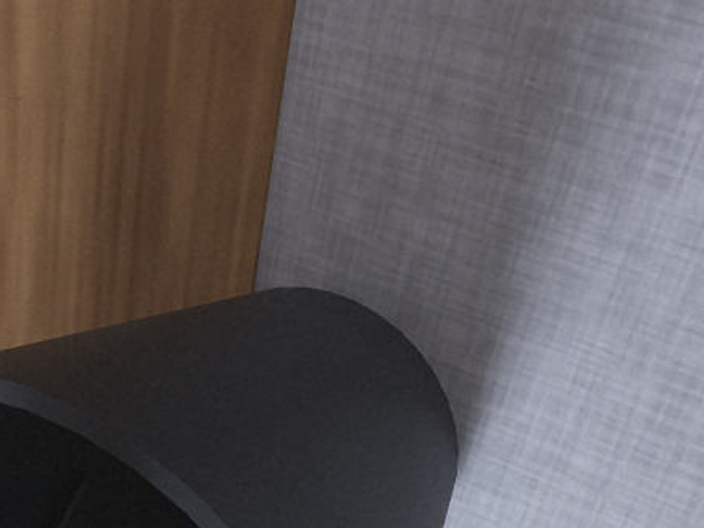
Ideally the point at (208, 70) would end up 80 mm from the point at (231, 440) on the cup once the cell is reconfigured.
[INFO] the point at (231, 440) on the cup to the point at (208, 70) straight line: 86 mm
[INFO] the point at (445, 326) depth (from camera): 155 mm
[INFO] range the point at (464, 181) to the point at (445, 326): 28 mm
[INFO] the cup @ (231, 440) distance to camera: 96 mm
